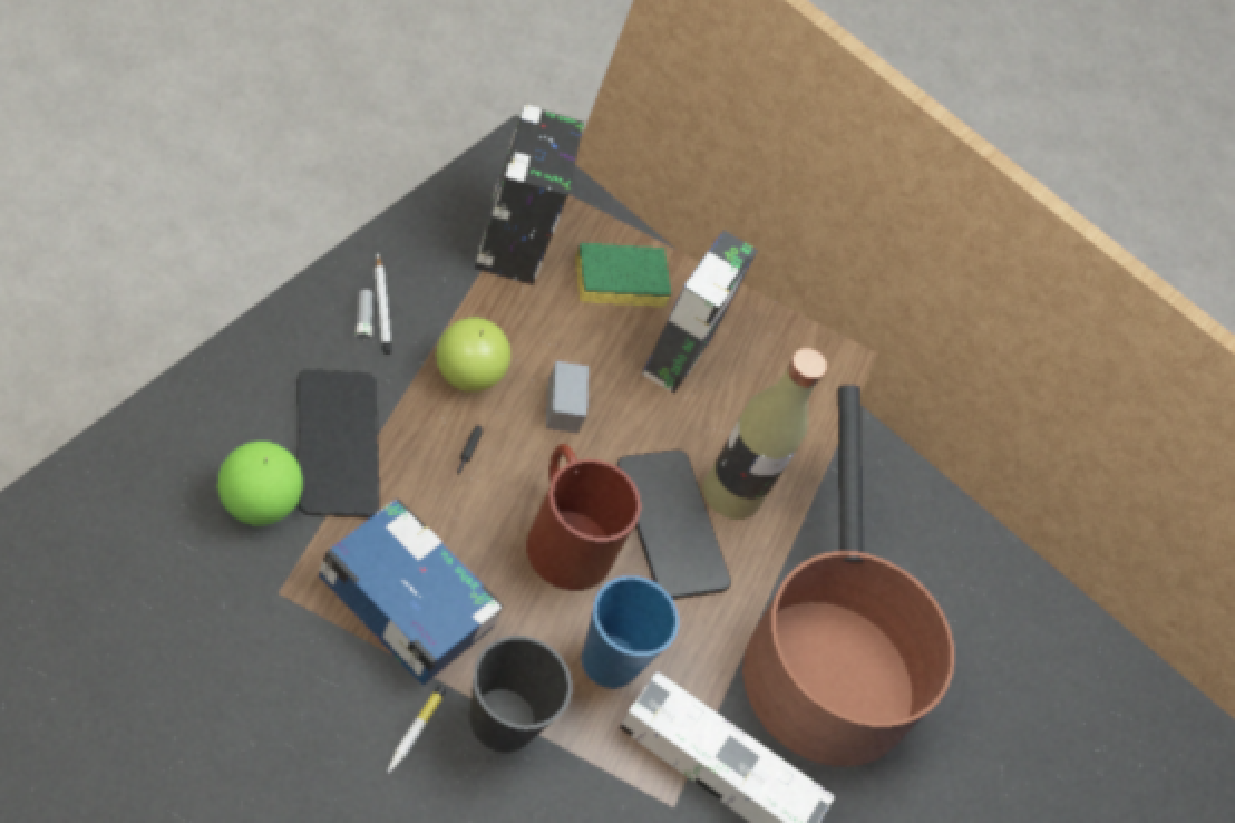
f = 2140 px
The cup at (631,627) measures 0.1m across.
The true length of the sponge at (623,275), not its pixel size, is 0.09m.
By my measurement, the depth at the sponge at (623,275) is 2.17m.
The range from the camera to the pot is 2.01m.
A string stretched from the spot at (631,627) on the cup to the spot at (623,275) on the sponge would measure 0.4m.
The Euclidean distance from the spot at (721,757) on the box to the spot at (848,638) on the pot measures 0.21m.
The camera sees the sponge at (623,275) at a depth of 2.17m.
